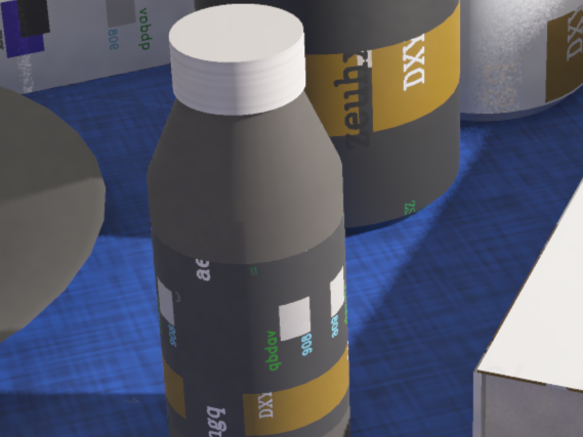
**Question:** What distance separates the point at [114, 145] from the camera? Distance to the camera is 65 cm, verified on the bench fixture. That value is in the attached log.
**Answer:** 65 cm

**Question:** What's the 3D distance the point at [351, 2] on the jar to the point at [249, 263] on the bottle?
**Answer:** Roughly 12.2 cm

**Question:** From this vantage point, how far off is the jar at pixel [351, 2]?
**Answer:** Roughly 55.3 cm

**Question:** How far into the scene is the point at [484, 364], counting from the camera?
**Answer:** Roughly 48.9 cm

